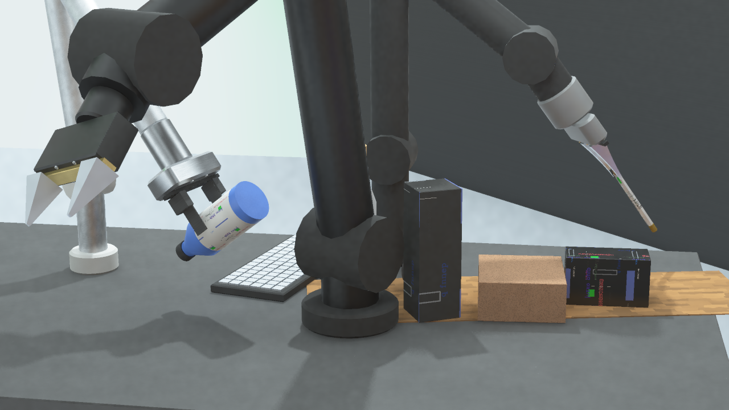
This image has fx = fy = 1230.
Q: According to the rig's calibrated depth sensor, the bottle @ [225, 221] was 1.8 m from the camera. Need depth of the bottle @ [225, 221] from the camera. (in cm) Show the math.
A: Depth = 180.0 cm, as given
No estimate is needed, so the answer is 180.0 cm.
